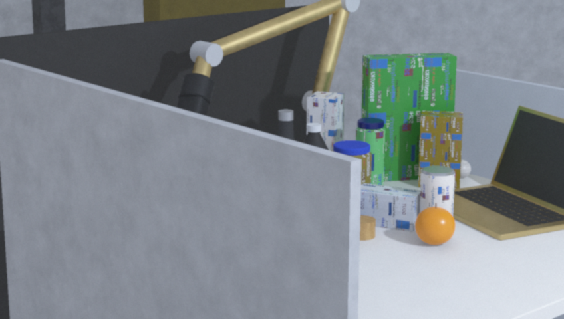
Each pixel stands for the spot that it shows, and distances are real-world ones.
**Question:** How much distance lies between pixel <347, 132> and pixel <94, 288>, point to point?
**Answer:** about 3.82 meters

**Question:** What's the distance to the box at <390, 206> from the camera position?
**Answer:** about 2.25 meters

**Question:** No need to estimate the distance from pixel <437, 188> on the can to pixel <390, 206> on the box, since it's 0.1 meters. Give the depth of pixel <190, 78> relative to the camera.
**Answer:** about 2.43 meters

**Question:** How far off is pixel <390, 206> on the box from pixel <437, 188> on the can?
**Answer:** 0.1 meters

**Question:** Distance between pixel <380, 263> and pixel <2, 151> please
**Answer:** about 0.78 meters

